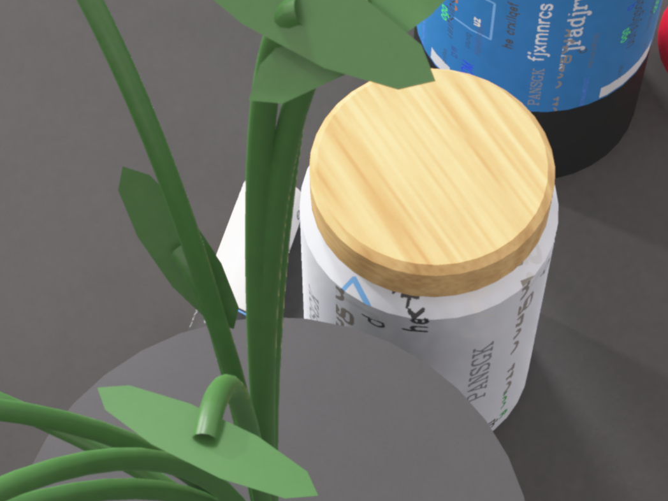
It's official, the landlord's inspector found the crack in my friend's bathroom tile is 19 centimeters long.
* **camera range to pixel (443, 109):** 47 centimeters
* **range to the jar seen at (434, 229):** 45 centimeters
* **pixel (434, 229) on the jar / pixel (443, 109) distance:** 4 centimeters
